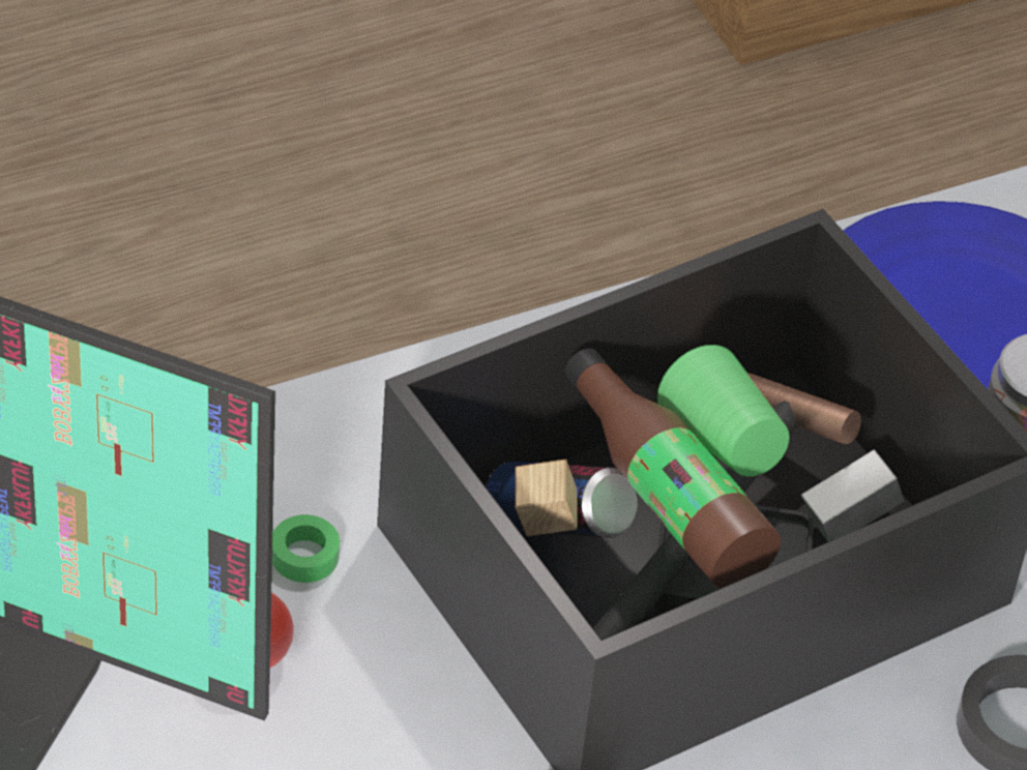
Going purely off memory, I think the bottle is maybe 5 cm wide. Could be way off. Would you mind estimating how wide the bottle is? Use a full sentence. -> In reality, the bottle is 6 cm wide.
